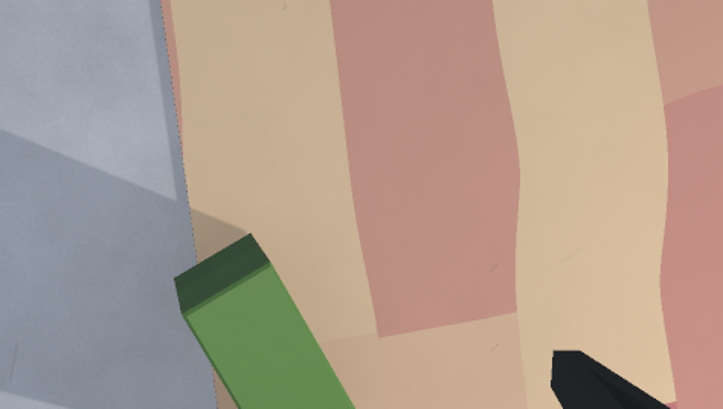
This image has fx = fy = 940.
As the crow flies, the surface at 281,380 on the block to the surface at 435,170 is 9.3 centimetres.
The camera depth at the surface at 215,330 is 26.8 centimetres.
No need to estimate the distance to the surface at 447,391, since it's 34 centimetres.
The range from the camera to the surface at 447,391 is 34 centimetres.
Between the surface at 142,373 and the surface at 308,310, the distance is 6 centimetres.
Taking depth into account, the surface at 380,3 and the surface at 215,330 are 12.1 centimetres apart.
